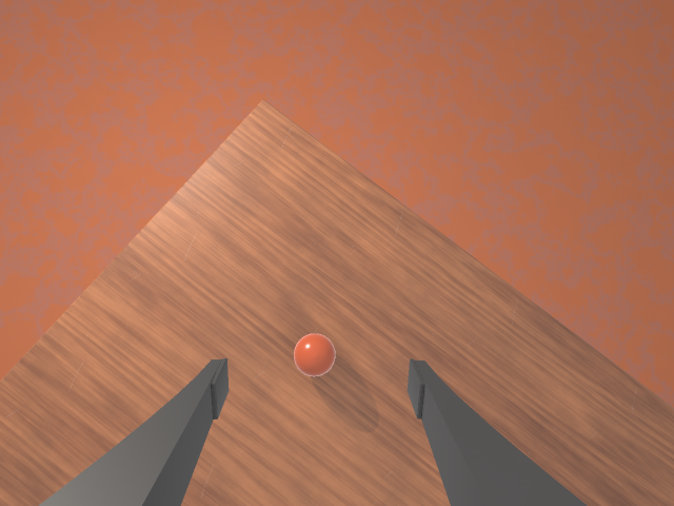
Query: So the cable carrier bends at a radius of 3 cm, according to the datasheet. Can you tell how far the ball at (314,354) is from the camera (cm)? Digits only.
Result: 39.7
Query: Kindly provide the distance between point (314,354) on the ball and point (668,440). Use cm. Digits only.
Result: 44.4
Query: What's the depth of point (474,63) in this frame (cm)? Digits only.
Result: 146.5
